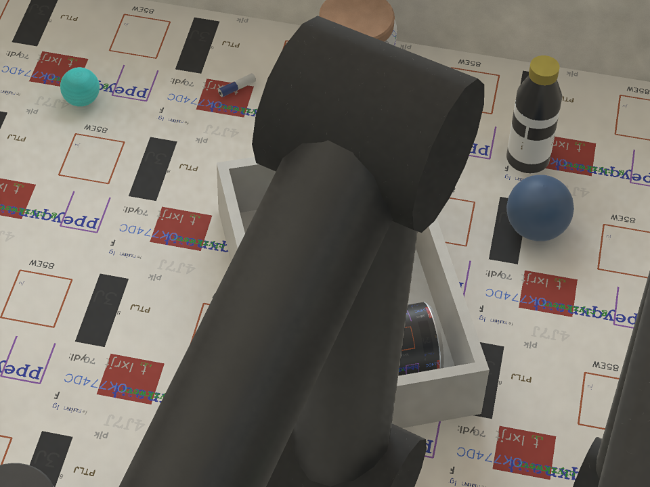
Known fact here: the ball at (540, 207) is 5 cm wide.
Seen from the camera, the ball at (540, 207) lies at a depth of 123 cm.
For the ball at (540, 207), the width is 5 cm.
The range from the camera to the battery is 135 cm.
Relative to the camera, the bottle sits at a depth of 126 cm.
